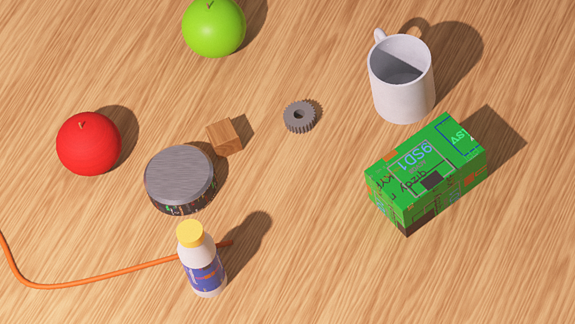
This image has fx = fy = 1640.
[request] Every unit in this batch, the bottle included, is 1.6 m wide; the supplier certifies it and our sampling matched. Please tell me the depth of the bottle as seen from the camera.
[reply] 1.83 m.
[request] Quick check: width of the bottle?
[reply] 1.6 m can't be right. It looks like about 0.04 m.
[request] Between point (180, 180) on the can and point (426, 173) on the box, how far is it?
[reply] 0.3 m.
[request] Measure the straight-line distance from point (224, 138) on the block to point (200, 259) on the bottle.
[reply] 0.2 m.
